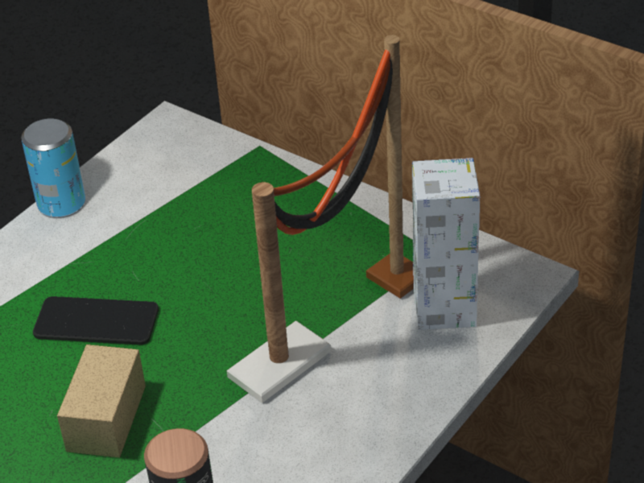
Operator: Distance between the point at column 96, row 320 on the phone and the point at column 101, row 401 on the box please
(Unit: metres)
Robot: 0.2 meters
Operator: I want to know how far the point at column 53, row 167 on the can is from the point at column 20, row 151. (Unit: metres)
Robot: 1.24 meters
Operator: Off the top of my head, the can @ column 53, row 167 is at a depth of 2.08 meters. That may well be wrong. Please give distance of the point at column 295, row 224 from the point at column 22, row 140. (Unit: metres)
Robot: 0.47 meters
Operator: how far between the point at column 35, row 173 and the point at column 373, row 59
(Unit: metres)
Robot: 0.49 meters
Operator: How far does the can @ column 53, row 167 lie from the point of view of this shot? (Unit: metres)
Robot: 1.94 meters
